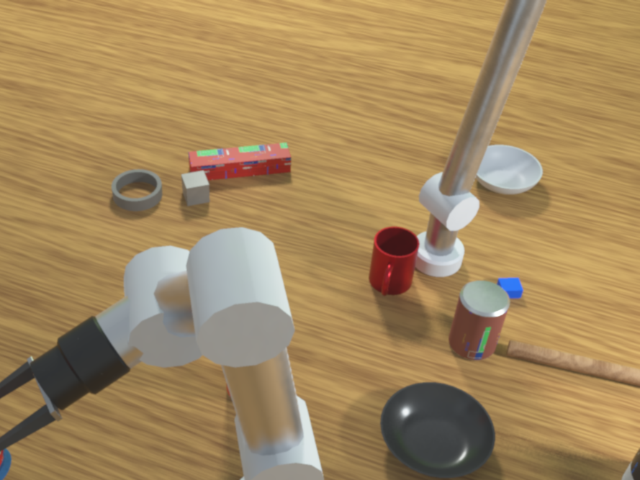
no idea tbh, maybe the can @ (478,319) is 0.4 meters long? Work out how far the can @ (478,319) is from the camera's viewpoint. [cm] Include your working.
Actual span ≈ 12.5 cm
Edge pixels: (468, 358), (489, 281)
Apparent span = √((489 - 468)² + (358 - 281)²) = 80 px
Focal length ≈ 850 px
Depth = focal length × actual span / apparent span = 850 × 12.5 / 80 = 132.8 cm
